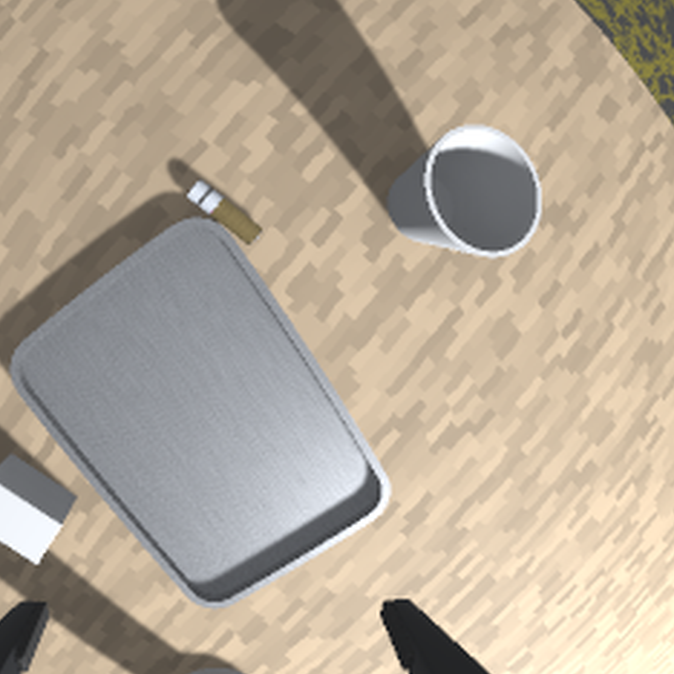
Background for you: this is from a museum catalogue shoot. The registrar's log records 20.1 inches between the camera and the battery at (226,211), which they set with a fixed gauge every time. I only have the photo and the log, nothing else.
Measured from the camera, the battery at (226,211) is 20.1 inches away.
